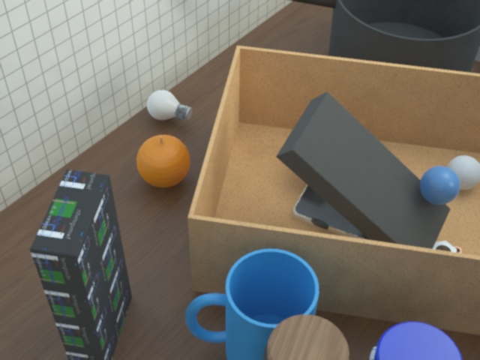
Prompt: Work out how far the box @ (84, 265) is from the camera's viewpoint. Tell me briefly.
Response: The camera is separated from the box @ (84, 265) by 21.6 inches.

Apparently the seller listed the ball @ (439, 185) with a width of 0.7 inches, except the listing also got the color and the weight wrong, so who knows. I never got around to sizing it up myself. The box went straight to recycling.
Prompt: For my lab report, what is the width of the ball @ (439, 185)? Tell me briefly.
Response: In reality, the ball @ (439, 185) is 1.5 inches wide.

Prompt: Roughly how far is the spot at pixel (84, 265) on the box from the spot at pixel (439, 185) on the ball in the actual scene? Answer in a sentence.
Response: From the spot at pixel (84, 265) on the box to the spot at pixel (439, 185) on the ball it is 14.2 inches.

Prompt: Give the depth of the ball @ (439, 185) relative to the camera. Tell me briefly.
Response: The depth at the ball @ (439, 185) is 27.6 inches.

